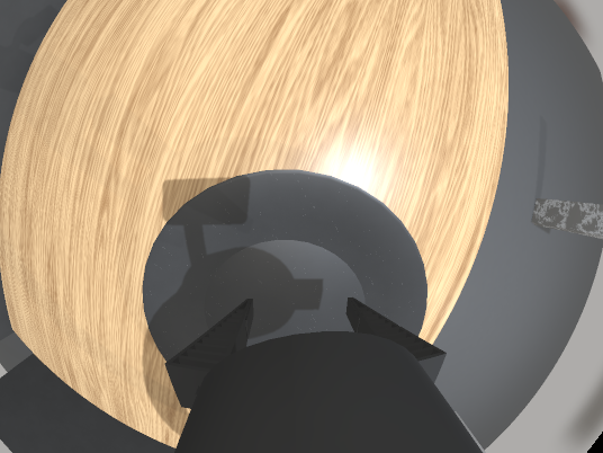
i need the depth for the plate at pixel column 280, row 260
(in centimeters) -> It's 19.8 cm away.
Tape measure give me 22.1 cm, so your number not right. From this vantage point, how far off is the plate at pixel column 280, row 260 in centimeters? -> The depth is 22.1 cm.
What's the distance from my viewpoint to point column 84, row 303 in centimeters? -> 22 cm.
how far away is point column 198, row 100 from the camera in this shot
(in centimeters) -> Depth: 19.5 cm.
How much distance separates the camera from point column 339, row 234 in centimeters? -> It's 21.5 cm away.
